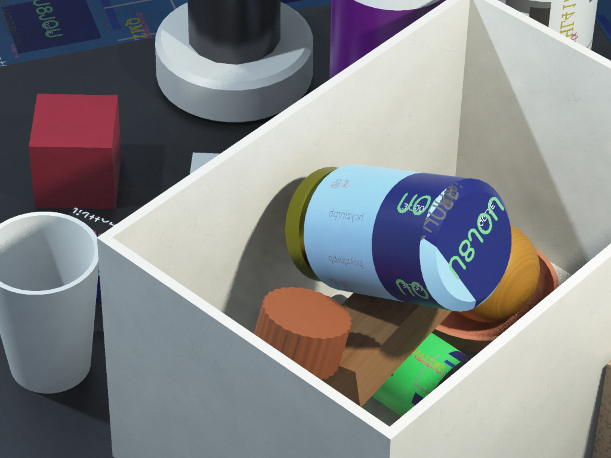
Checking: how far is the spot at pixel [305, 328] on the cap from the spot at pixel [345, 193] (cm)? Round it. I get 8 cm.
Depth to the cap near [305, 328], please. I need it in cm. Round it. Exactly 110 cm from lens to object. 110 cm.
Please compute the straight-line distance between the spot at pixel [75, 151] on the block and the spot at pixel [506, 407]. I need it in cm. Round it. I get 37 cm.
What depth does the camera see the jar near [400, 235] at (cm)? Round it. The depth is 109 cm.
